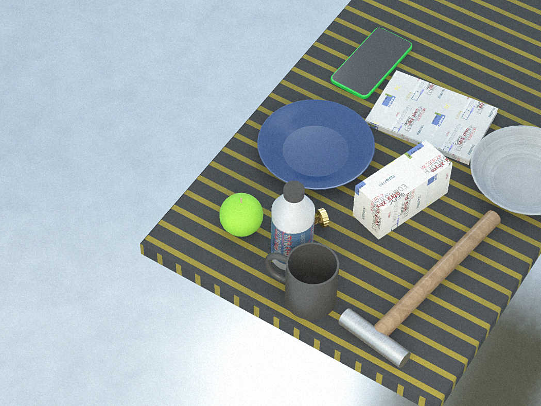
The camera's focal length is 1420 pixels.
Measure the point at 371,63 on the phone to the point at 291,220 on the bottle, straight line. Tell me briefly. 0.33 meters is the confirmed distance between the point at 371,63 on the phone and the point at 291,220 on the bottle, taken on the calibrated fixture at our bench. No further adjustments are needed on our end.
Straight line: 0.33 meters.
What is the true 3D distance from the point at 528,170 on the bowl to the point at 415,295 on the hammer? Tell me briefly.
0.24 meters
